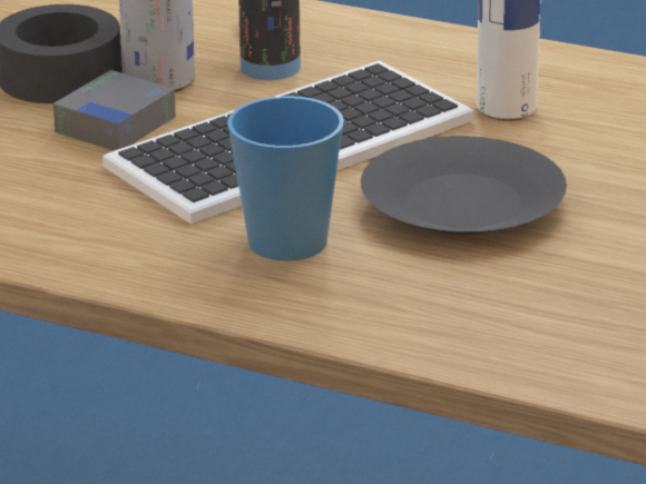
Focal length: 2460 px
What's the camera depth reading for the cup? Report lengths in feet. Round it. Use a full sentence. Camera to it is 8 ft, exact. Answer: The distance from the camera to the cup is 8 ft.
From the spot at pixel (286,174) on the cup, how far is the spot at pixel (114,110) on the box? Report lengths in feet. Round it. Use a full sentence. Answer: From the spot at pixel (286,174) on the cup to the spot at pixel (114,110) on the box it is 1 ft.
